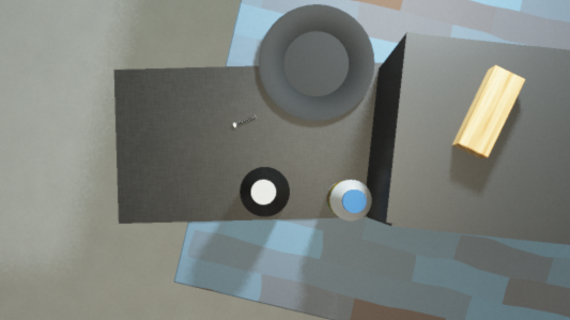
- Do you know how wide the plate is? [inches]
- About 6.6 inches across.
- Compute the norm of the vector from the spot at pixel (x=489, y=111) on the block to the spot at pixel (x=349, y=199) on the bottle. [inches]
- Roughly 8.2 inches.
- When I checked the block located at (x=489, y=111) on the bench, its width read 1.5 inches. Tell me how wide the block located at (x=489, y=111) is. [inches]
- 1.5 inches
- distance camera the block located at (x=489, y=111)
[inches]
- The camera is 28.4 inches from the block located at (x=489, y=111).
